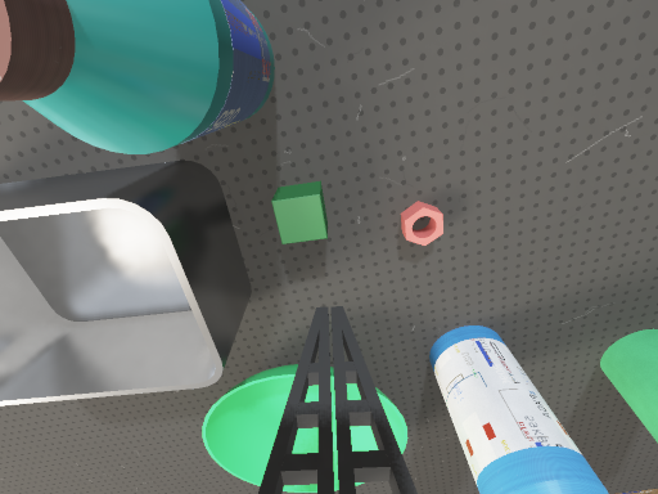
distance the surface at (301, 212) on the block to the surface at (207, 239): 5.7 cm
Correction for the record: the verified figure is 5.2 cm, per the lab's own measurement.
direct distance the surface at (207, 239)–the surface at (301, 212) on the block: 5.2 cm
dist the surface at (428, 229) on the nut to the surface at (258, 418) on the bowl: 23.8 cm
